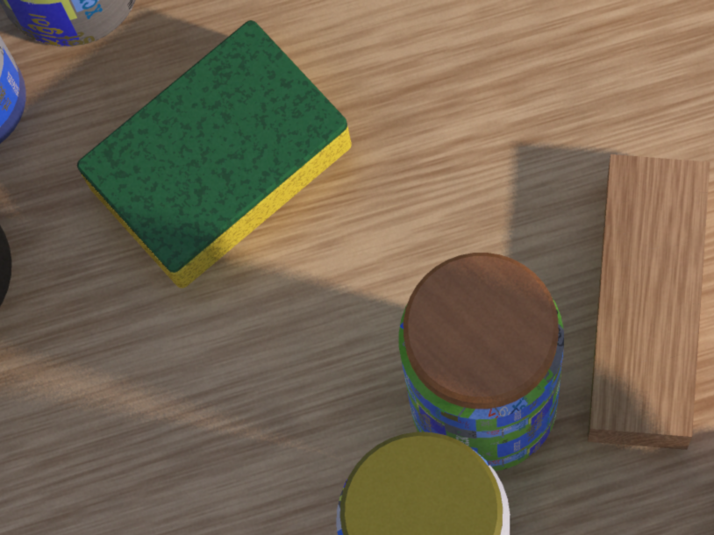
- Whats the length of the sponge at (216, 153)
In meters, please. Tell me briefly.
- Maybe 0.105m.
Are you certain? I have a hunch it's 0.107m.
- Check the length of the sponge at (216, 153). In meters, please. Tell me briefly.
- Around 0.105m long.
